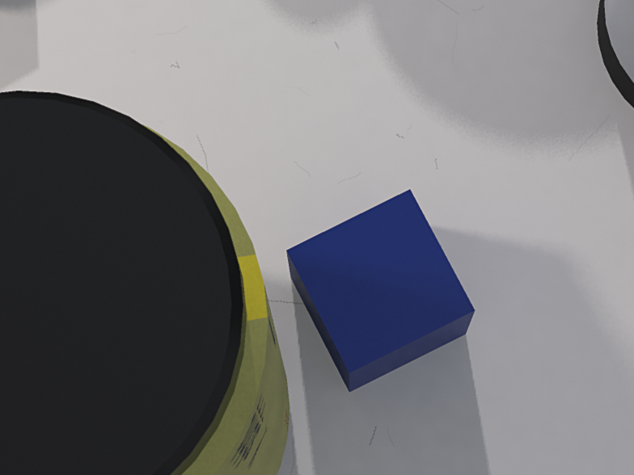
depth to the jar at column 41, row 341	30.8 cm
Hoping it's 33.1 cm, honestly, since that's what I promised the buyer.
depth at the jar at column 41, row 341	30.8 cm
